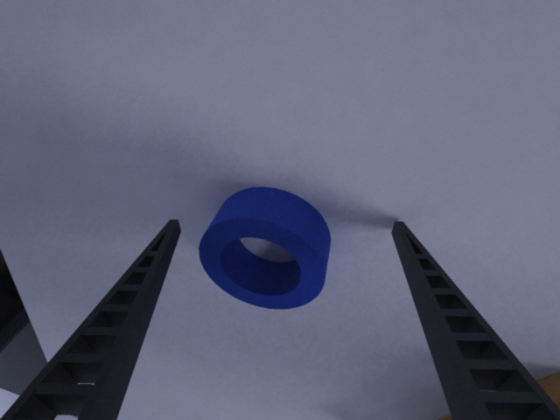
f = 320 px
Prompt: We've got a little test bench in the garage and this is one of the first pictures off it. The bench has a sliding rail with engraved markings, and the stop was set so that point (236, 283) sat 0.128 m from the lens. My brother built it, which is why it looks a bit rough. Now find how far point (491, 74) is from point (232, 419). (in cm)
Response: Straight line: 30.7 cm.

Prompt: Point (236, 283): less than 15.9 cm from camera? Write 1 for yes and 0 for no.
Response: 1

